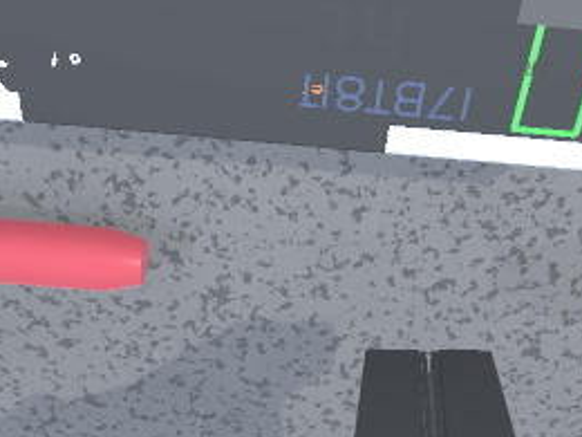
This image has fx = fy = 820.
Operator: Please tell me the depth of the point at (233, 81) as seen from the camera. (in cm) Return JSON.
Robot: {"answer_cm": 9.7}
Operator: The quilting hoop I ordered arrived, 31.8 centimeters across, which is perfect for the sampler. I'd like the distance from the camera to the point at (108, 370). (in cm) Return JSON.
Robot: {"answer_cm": 16.6}
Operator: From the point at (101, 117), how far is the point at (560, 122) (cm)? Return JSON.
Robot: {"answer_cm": 5.6}
